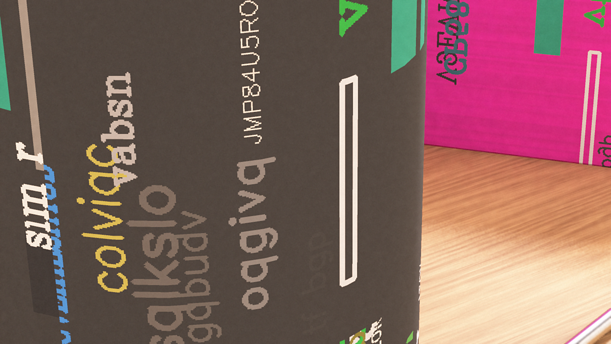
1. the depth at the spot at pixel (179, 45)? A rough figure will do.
19 cm or so.
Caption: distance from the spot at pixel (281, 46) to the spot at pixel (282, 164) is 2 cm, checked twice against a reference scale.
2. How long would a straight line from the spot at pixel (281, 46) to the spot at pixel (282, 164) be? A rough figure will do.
Straight line: 2 cm.
